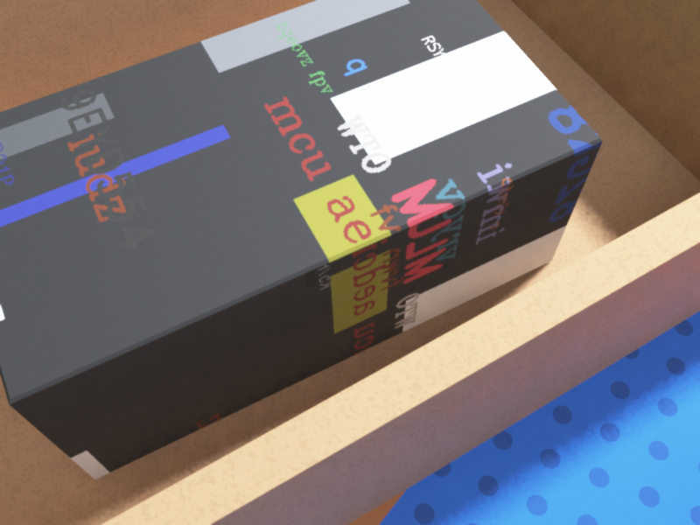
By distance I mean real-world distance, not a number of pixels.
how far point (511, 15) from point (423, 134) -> 14.9 cm
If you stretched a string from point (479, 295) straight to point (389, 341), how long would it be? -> 3.5 cm
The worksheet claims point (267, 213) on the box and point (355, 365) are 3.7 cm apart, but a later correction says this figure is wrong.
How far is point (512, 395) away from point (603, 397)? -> 5.4 cm
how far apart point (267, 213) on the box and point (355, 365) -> 7.1 cm
